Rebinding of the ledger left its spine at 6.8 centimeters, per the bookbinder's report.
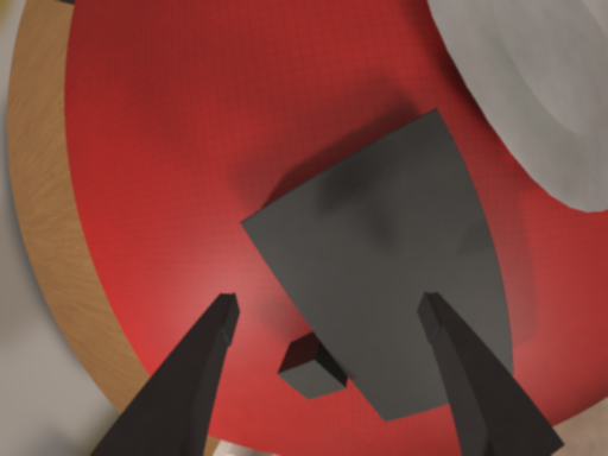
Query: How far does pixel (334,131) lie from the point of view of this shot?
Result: 14.8 centimeters
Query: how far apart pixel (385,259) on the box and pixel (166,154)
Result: 18.3 centimeters
